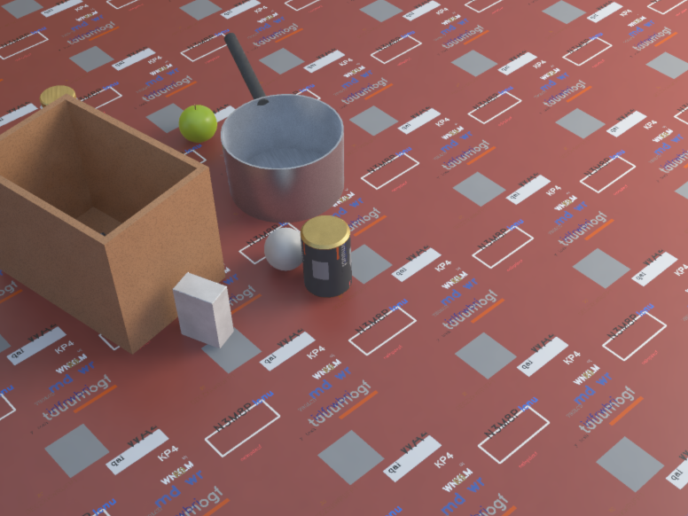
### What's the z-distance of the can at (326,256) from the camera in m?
1.64 metres

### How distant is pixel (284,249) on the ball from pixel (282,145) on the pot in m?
0.32 metres

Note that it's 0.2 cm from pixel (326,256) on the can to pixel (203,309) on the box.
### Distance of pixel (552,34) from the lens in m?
2.21 metres

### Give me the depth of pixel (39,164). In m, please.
1.73 metres

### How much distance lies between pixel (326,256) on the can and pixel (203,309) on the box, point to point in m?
0.2 cm can't be right. It looks like about 0.2 metres.

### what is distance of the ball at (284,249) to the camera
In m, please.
1.7 metres

